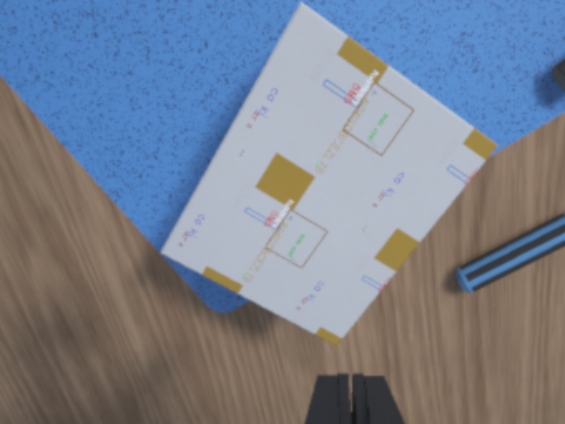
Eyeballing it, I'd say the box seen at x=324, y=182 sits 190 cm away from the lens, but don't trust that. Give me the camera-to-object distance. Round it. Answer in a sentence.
The camera is 17 cm from the box seen at x=324, y=182.

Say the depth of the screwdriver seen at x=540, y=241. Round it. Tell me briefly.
Close to 25 cm.

